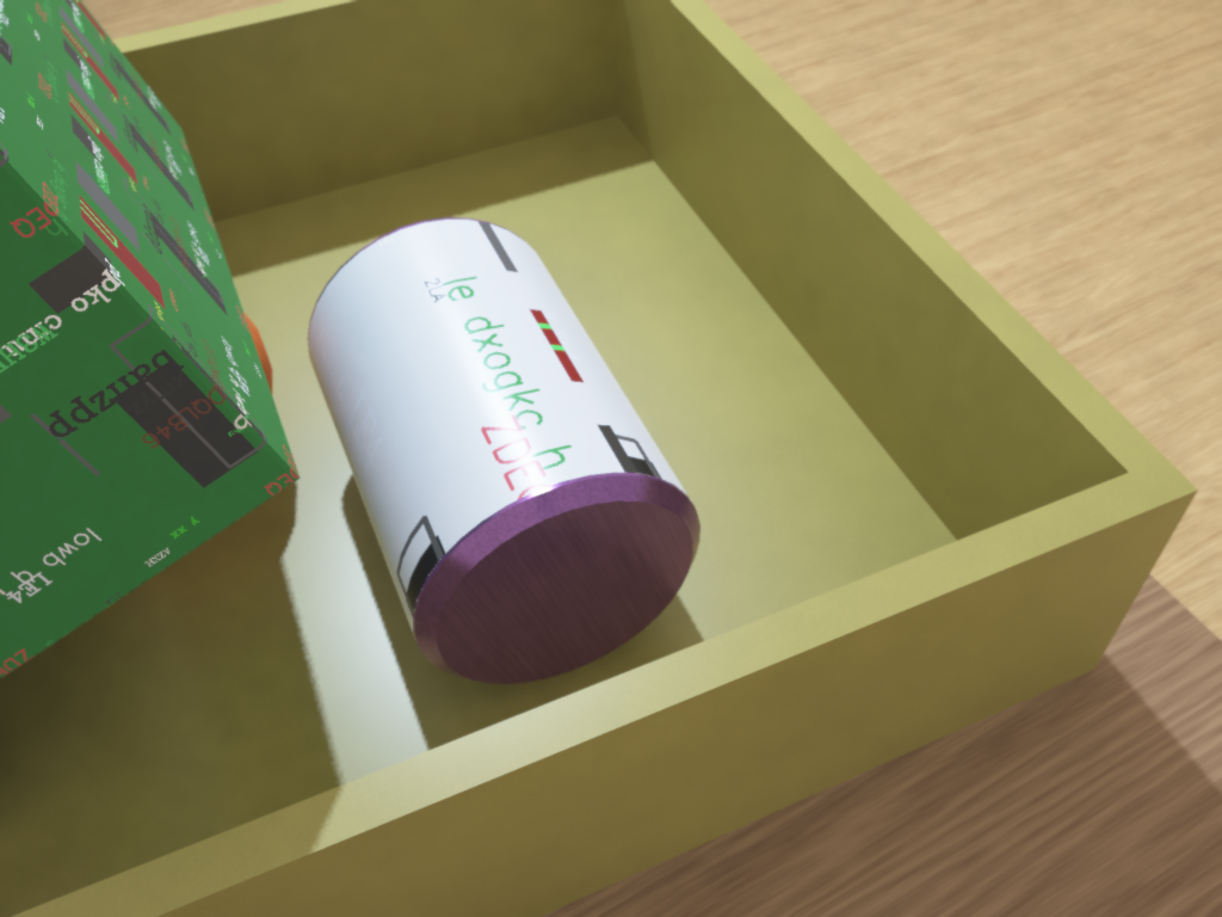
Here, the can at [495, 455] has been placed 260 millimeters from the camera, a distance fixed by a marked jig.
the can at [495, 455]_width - 71 millimeters
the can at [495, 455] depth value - 260 millimeters
